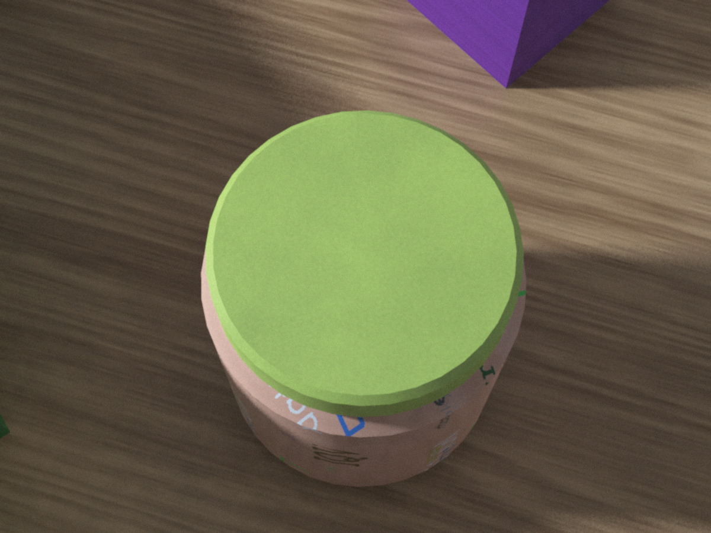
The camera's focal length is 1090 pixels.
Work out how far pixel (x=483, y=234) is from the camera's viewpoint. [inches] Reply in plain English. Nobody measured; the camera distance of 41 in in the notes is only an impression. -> The camera sees pixel (x=483, y=234) at a depth of 10.4 in.
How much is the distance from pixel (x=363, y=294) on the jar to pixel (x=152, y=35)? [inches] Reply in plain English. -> In the real scene, pixel (x=363, y=294) on the jar and pixel (x=152, y=35) are separated by 7.1 in, point to point.
